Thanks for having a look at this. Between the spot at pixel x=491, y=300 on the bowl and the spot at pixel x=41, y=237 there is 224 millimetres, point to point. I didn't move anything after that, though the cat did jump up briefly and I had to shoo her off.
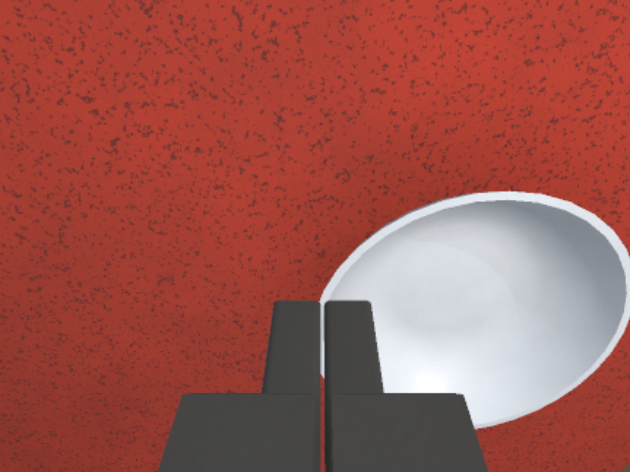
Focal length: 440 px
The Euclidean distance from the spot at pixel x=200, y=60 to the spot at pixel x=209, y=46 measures 7 millimetres.
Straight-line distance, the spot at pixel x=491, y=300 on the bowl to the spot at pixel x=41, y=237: 224 millimetres.
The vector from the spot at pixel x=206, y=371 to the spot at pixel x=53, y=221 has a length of 117 millimetres.
